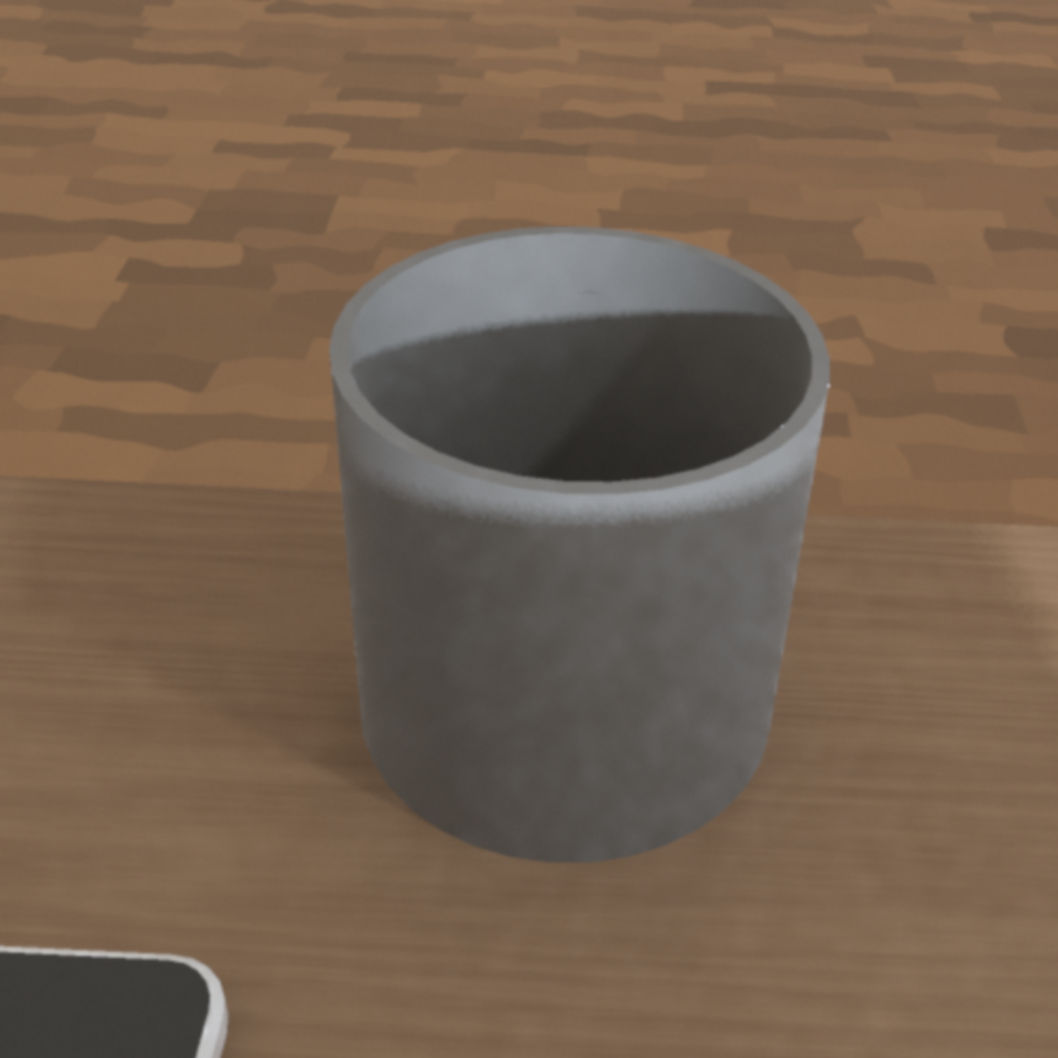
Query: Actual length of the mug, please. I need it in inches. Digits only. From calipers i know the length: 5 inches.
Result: 5
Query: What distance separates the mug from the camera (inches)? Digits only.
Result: 9.1
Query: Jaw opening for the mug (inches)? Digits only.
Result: 3.3
